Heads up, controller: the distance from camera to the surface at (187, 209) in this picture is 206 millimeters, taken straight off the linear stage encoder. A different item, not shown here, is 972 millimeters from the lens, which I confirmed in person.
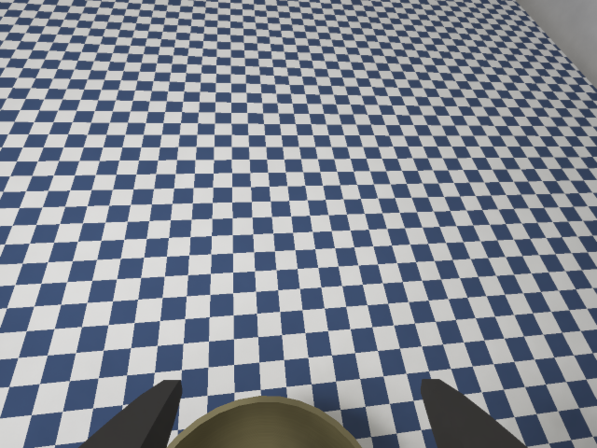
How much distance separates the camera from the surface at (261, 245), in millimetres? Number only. 198
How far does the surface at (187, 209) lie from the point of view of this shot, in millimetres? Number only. 206
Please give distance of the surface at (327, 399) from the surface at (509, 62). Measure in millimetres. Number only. 367
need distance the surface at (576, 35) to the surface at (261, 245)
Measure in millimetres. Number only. 432
